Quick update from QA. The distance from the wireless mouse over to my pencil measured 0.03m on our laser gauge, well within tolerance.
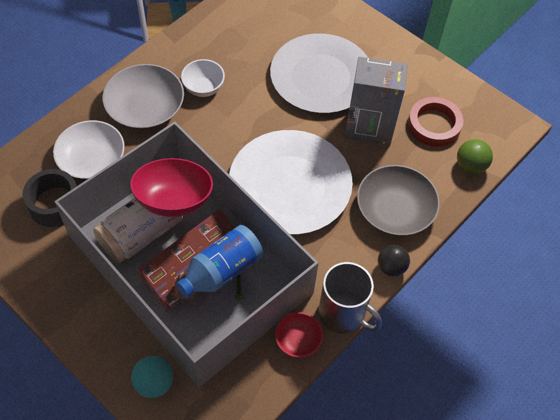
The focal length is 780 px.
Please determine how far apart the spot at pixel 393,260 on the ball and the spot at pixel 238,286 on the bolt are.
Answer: 0.27m
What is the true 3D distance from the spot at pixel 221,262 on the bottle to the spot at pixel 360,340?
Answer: 0.9m
